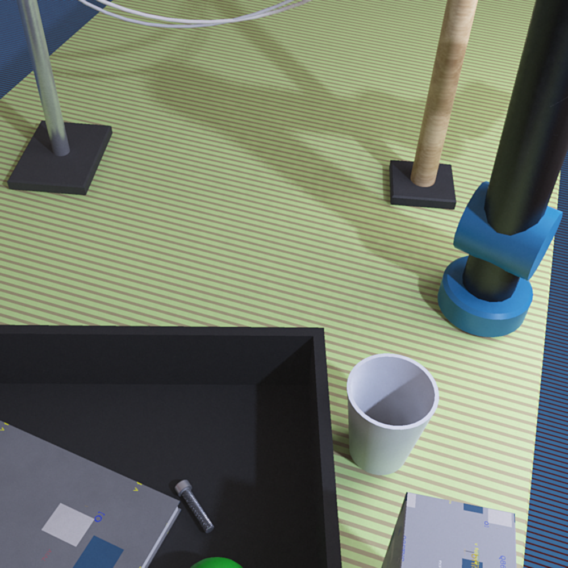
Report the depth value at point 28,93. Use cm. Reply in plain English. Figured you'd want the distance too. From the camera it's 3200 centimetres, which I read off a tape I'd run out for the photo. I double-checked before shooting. 3200 centimetres can't be right. It looks like about 99.5 centimetres.
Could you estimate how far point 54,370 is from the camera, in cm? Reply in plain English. It's 64.1 centimetres away.
